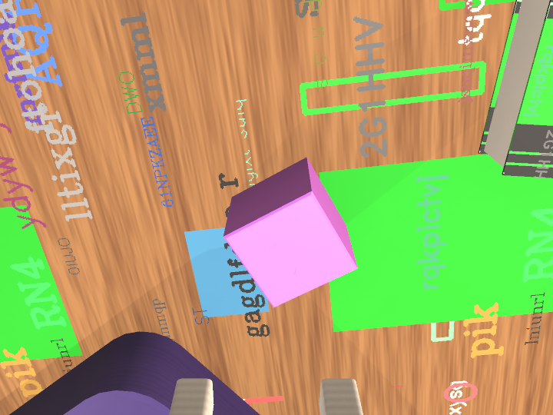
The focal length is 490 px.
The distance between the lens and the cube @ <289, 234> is 20 centimeters.
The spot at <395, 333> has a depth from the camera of 27 centimeters.
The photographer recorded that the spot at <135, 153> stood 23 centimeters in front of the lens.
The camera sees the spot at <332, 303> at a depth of 27 centimeters.
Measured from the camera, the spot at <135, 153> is 23 centimeters away.
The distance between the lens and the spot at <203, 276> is 26 centimeters.
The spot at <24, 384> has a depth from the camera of 29 centimeters.
